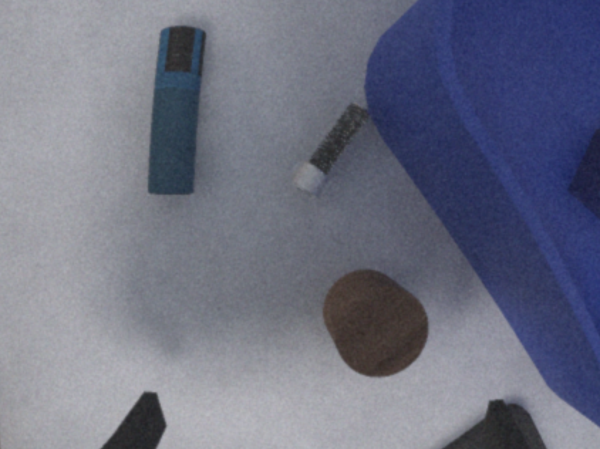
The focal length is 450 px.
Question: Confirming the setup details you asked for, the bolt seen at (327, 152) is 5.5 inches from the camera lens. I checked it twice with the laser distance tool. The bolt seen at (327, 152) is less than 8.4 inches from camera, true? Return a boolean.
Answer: true

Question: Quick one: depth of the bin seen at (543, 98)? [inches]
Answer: approx. 6 inches

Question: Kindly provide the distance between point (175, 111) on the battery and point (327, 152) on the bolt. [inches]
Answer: approx. 1.9 inches

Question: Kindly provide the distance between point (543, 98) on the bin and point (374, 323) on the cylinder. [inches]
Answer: approx. 4.3 inches

